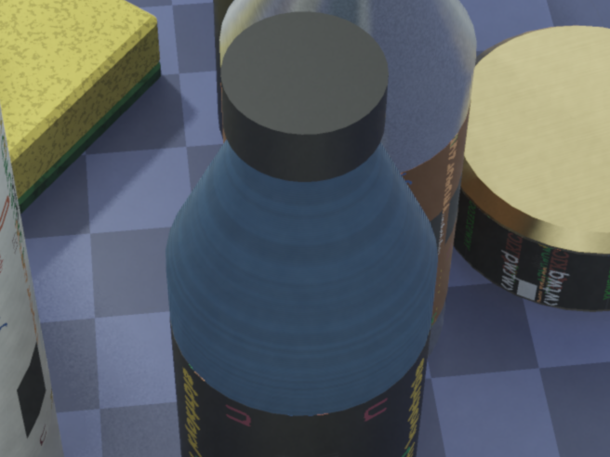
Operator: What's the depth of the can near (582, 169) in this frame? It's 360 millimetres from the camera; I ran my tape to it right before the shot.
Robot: It's 360 millimetres, as stated.
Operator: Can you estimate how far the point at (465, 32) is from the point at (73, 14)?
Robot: It comes to 119 millimetres.
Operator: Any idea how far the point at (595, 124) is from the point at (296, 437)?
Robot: 127 millimetres
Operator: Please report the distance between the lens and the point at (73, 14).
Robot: 394 millimetres from the camera.
